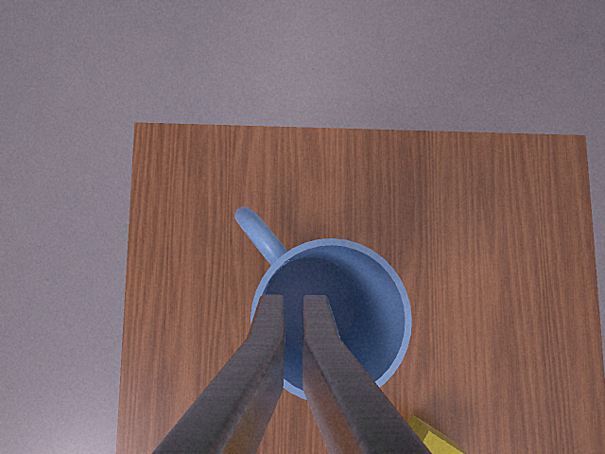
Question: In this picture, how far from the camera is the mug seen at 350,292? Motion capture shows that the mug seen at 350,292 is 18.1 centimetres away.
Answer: 18.1 centimetres

